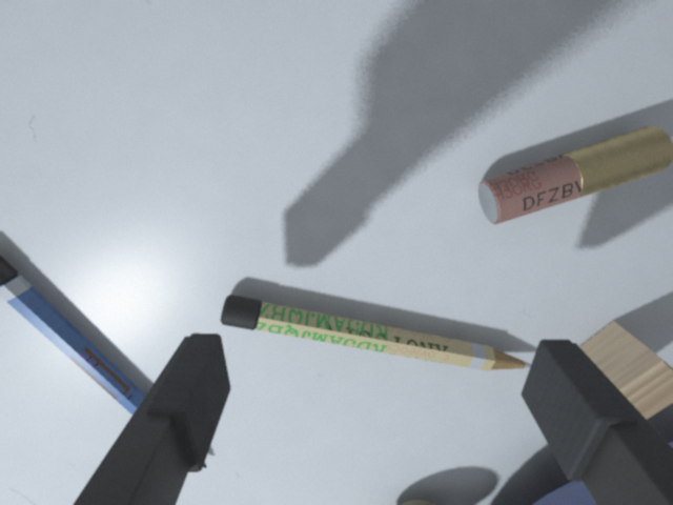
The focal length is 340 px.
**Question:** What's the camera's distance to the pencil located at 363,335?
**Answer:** 12.4 cm

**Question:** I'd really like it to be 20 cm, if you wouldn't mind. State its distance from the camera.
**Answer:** 12.4 cm

